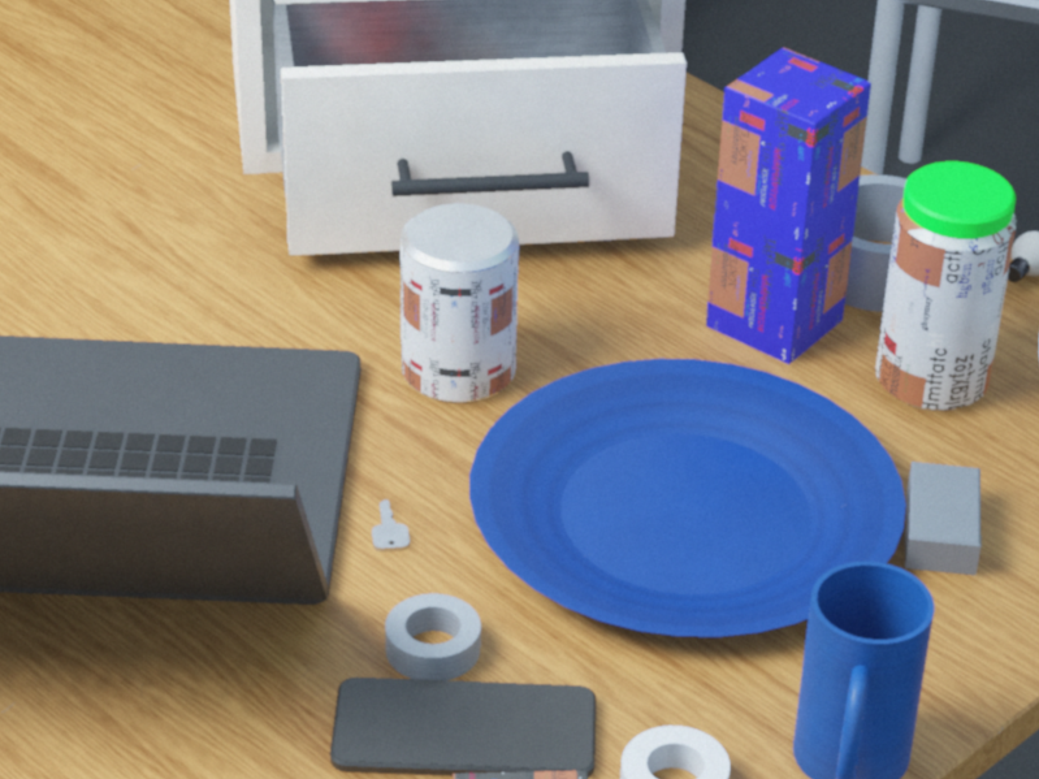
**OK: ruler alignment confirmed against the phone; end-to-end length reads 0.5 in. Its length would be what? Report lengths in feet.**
0.5 in can't be right. It looks like about 0.5 feet.

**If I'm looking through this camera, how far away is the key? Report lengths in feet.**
Approximately 5.3 feet.

